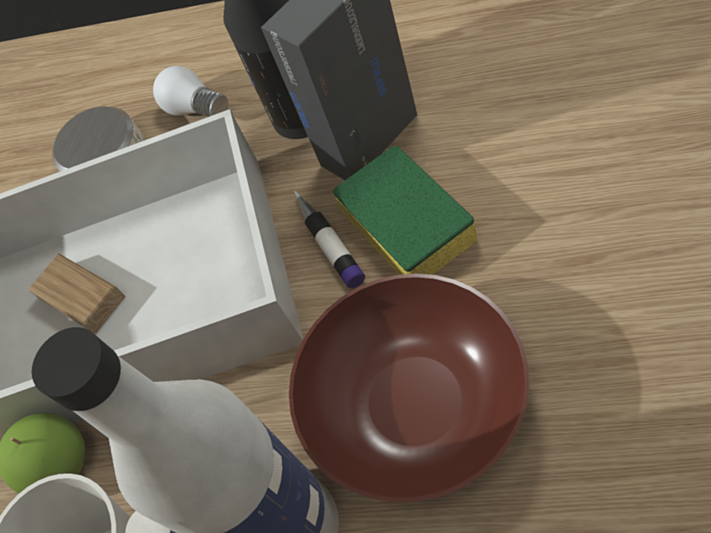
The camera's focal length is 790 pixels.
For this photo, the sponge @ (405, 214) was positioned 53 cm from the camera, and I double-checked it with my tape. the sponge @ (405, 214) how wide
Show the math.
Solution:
Depth = 53.0 cm (from the question)
Opposite edges: (372, 245), (438, 184)
Size in the image = √((438 − 372)² + (245 − 184)²) = 90 px
Actual size = depth × size in the image / focal length = 53.0 × 90 / 790 = 6.0 cm
